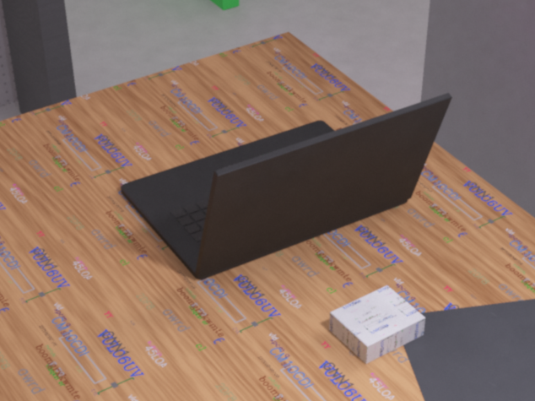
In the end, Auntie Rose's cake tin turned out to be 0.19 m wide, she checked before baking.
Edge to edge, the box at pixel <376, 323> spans 0.09 m.
